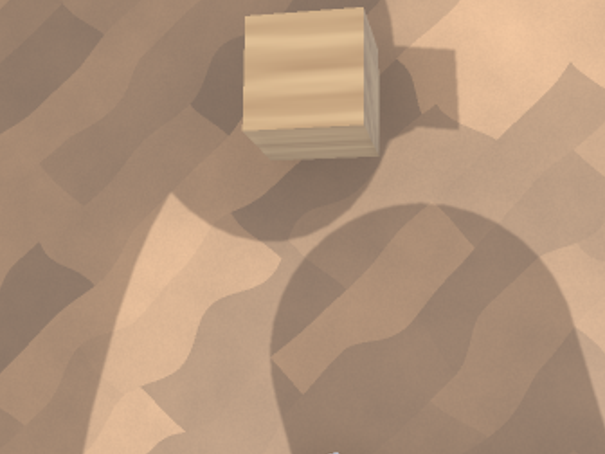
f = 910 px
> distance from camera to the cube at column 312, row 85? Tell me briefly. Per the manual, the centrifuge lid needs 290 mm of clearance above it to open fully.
Approximately 253 mm.
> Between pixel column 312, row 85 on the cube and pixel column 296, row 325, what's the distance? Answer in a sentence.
I'd say 73 mm.
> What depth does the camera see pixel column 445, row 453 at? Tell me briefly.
262 mm or so.
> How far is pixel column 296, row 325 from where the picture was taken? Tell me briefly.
Depth: 277 mm.
